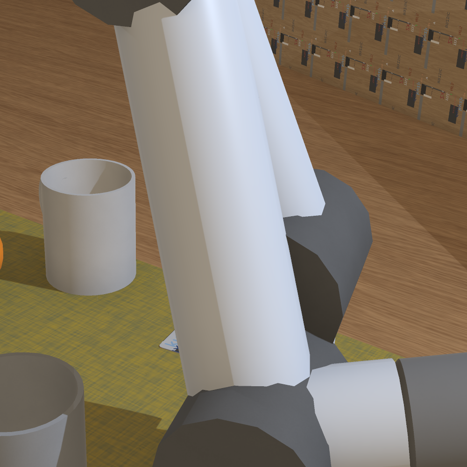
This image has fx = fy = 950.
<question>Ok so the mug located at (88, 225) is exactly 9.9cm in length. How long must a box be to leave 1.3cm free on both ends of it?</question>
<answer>12.5cm</answer>
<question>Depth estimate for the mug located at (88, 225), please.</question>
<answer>roughly 63.4cm</answer>
